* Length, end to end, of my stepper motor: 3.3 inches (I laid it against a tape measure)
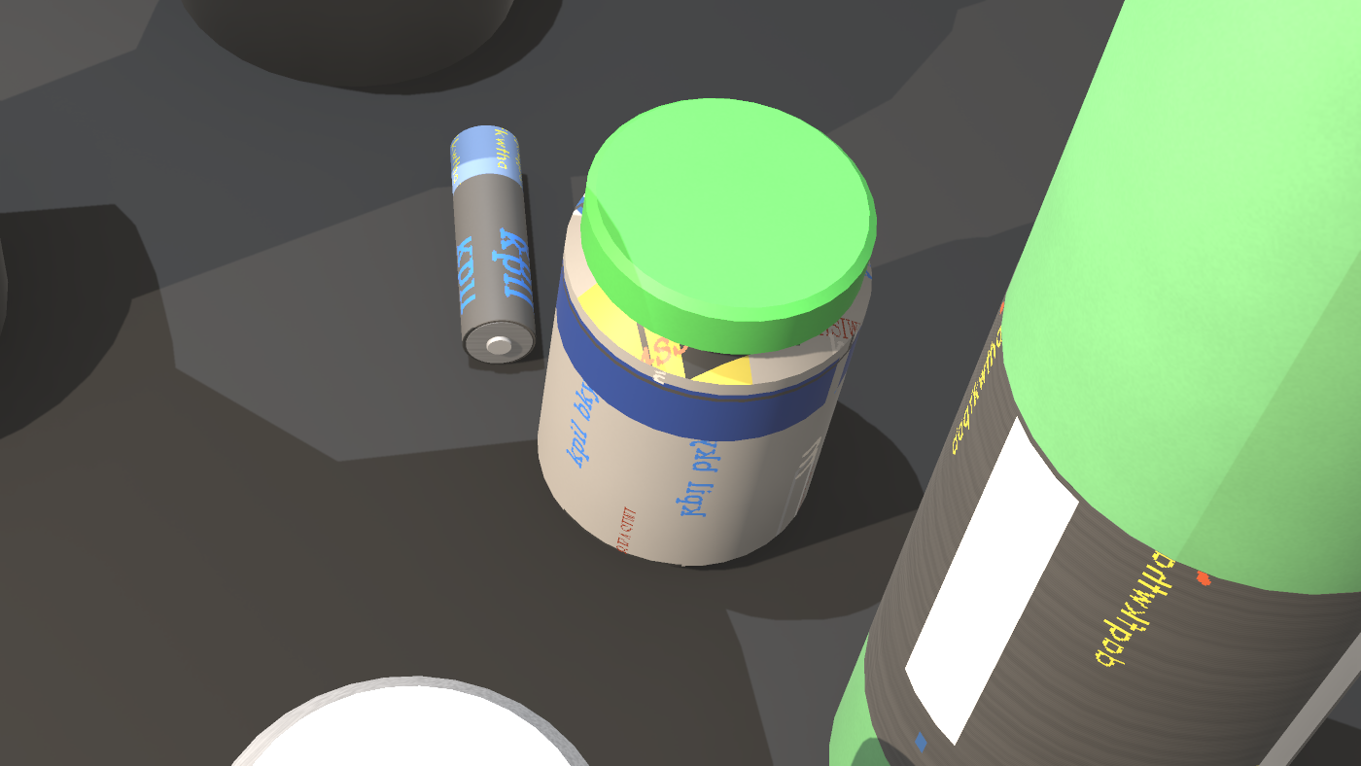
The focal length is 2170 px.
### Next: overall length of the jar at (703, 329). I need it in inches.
4.3

